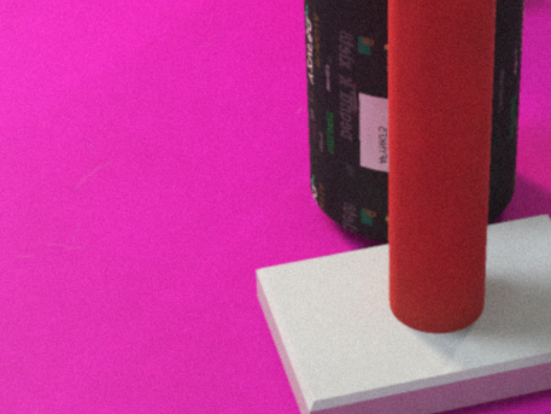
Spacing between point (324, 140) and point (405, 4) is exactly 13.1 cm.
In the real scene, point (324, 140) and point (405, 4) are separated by 13.1 cm, point to point.
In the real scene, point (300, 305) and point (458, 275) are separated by 6.1 cm, point to point.
